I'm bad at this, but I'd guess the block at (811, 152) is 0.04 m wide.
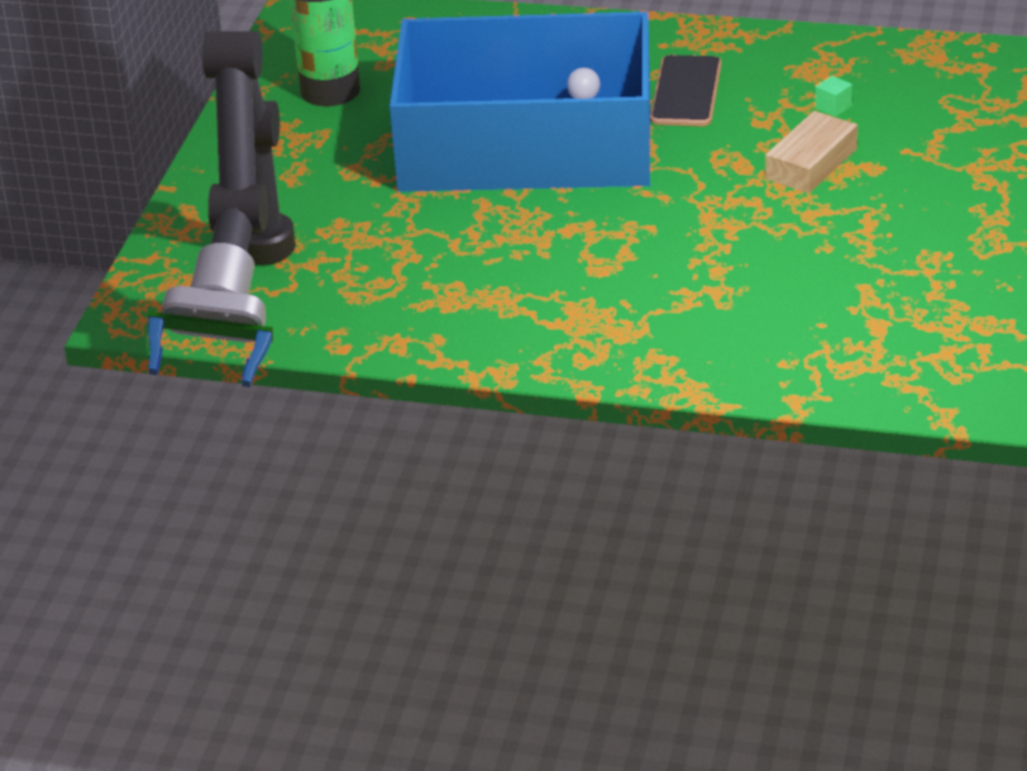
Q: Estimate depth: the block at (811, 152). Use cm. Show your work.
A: True size ≈ 7.0 cm
Edge pixels: (792, 130), (830, 172)
Size in pixels = √((830 - 792)² + (172 - 130)²) = 57 px
Focal length ≈ 2770 px
Depth = focal length × true size / size in pixels = 2770 × 7.0 / 57 = 340.2 cm
